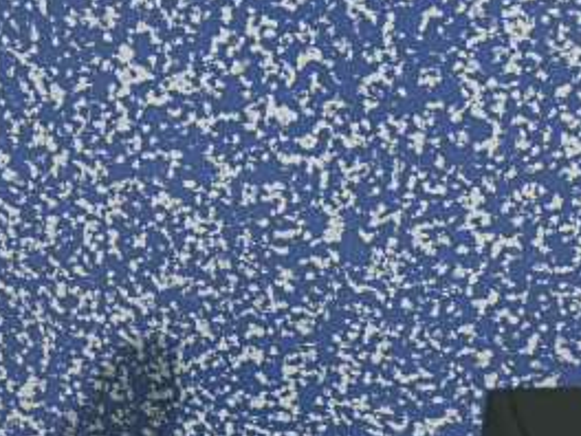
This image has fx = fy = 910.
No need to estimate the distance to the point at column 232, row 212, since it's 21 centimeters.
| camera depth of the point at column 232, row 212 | 21 centimeters |
